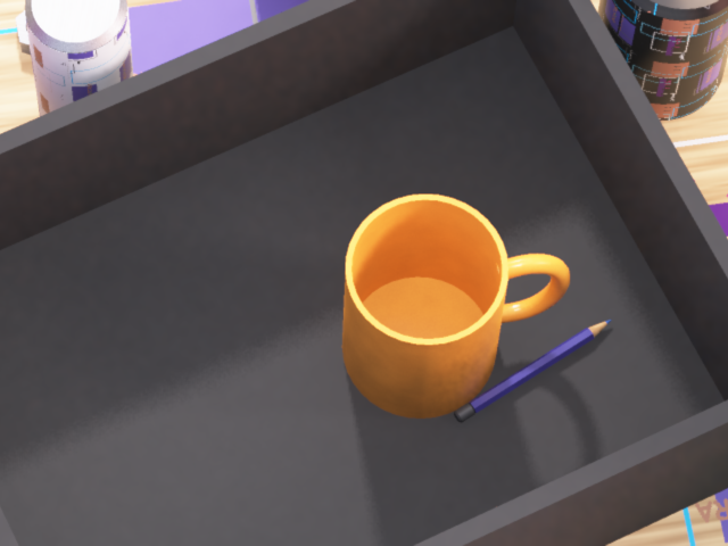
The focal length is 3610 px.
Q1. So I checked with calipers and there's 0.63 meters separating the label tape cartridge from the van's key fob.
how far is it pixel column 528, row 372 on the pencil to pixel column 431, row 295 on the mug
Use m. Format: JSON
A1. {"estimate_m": 0.07}

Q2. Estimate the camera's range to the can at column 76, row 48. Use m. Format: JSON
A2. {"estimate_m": 1.85}

